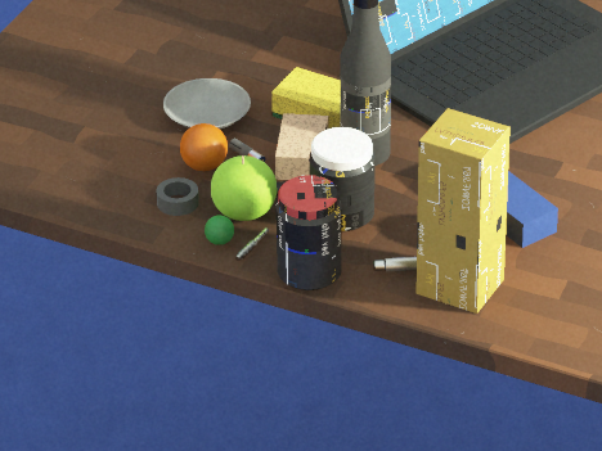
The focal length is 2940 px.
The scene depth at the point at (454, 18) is 370 centimeters.
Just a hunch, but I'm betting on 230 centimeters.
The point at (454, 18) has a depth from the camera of 370 centimeters.
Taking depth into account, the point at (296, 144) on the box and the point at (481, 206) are 36 centimeters apart.
